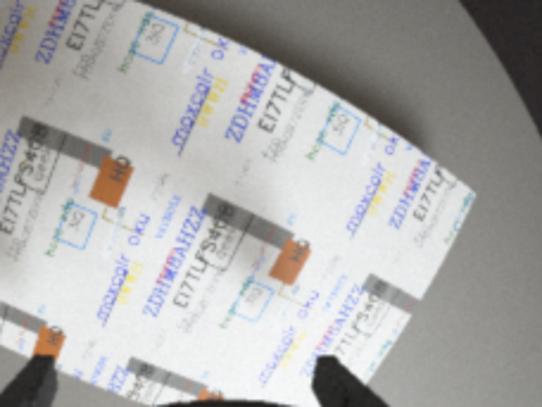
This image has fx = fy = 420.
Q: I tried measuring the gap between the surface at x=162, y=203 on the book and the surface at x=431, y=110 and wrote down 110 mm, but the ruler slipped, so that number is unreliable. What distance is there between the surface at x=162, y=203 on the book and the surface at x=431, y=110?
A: Just about 142 mm.
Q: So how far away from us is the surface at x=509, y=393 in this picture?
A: Maybe 261 mm.
